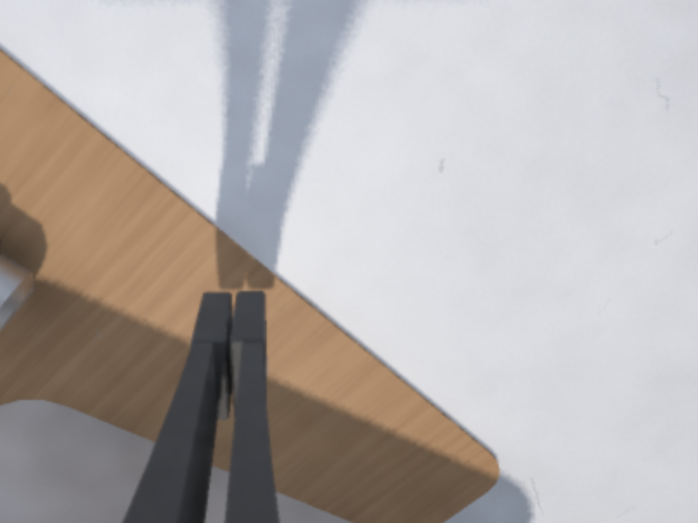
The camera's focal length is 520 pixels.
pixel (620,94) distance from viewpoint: 5.2 inches.
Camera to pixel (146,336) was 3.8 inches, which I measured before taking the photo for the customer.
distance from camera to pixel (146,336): 3.8 inches.
